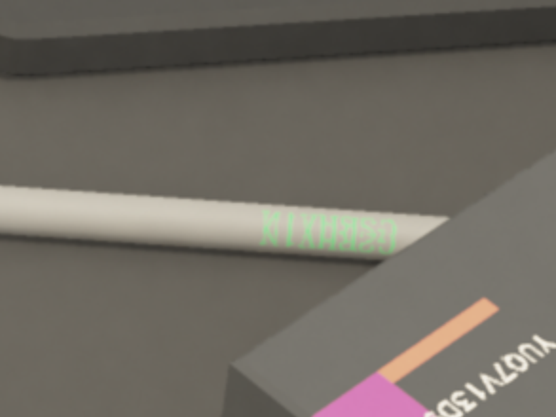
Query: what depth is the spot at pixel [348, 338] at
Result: 274 mm
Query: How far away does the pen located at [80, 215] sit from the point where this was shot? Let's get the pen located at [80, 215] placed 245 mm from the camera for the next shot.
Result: 408 mm
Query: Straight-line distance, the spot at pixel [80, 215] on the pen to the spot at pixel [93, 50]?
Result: 42 mm
